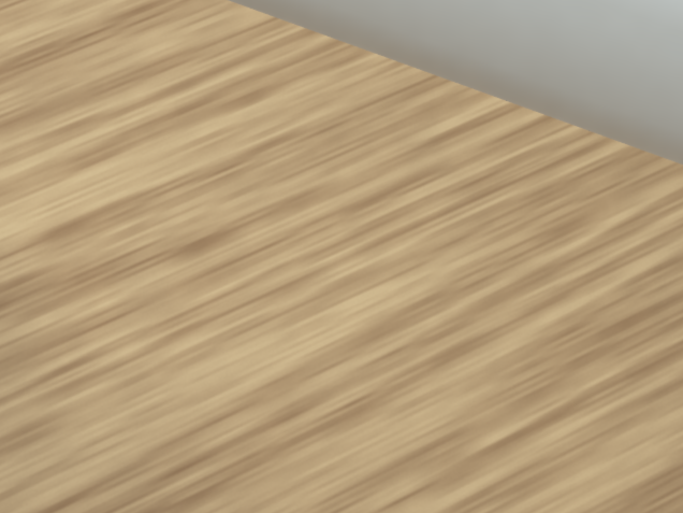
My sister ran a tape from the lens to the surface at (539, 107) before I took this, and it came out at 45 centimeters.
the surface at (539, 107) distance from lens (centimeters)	45
